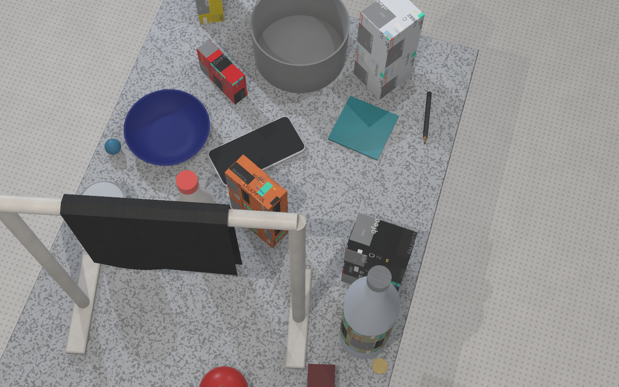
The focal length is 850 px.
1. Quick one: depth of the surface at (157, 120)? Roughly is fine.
It's 1.47m away.
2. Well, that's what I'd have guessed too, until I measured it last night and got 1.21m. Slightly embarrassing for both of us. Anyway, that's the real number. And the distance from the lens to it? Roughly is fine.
Based on your figure, 1.21m.
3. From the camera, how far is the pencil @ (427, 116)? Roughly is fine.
1.21m from the camera.
